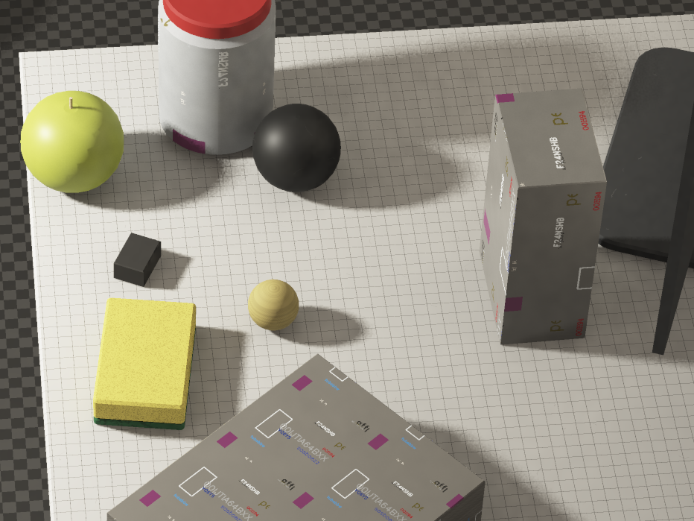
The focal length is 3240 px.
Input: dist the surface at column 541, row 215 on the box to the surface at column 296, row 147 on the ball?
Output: Approx. 0.23 m.
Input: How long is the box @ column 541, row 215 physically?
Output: Approx. 0.19 m.
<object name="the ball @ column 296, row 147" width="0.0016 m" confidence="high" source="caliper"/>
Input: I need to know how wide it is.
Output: About 0.07 m, going by the photo. Is 0.0016 m a typo?
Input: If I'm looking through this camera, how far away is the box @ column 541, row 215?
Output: Approx. 2.25 m.
